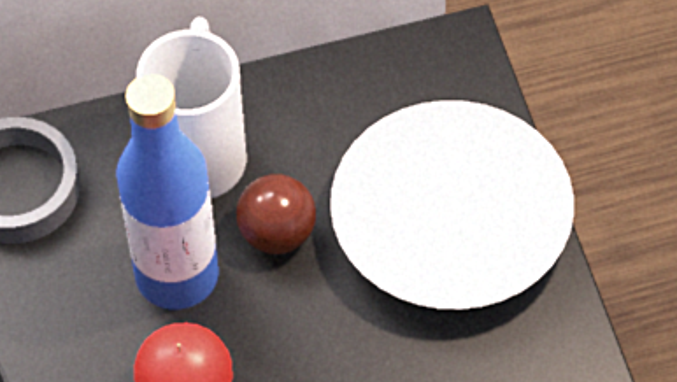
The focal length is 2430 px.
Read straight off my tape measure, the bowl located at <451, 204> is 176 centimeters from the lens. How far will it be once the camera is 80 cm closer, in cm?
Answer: 96 cm
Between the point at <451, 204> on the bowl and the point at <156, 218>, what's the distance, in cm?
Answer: Around 25 cm
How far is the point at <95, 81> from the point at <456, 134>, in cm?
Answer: Around 39 cm
